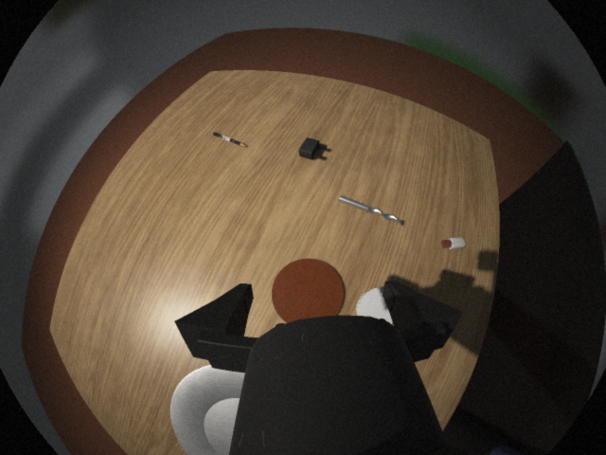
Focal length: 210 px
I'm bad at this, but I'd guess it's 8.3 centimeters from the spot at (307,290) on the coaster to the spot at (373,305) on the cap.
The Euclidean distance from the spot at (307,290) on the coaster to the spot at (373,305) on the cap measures 8.7 centimeters.
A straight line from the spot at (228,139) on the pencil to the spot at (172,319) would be 34.8 centimeters long.
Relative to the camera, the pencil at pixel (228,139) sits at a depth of 37.9 centimeters.
